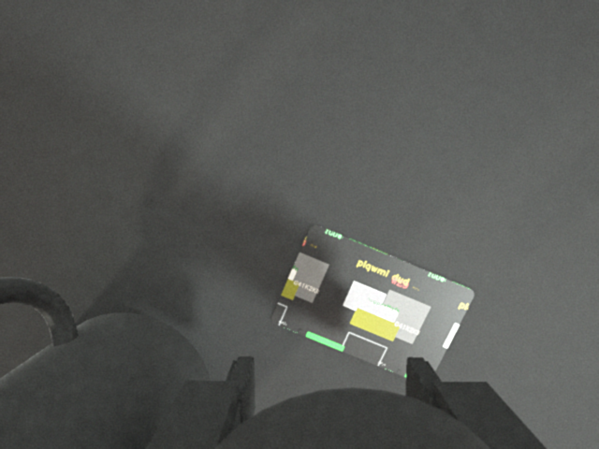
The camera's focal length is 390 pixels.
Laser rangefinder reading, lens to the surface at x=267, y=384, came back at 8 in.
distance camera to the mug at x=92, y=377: 6 in
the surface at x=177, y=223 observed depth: 8 in
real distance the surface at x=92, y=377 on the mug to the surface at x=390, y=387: 5 in
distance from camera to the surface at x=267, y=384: 8 in
